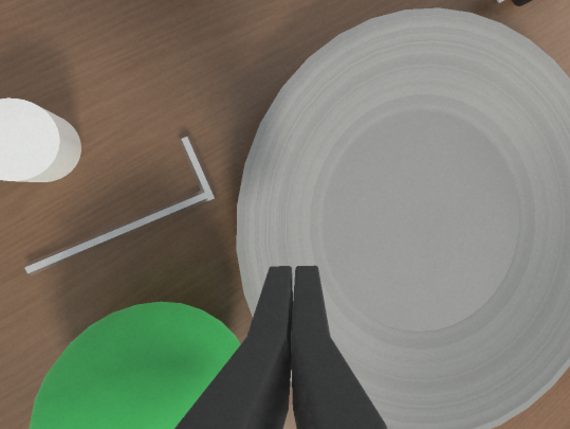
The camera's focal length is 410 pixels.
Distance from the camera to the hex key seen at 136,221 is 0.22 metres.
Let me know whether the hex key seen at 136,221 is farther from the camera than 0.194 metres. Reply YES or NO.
YES.
